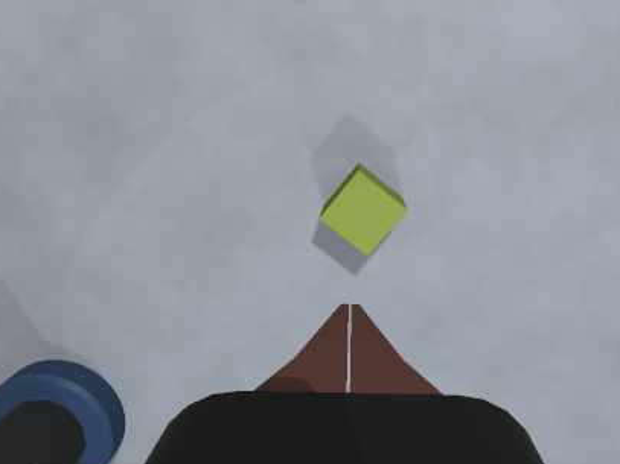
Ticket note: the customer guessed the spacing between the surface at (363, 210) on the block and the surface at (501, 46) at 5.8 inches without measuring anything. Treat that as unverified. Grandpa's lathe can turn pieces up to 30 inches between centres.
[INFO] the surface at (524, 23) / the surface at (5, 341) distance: 15.7 inches
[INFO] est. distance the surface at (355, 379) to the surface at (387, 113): 7.9 inches
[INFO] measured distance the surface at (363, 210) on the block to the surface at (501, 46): 5.1 inches
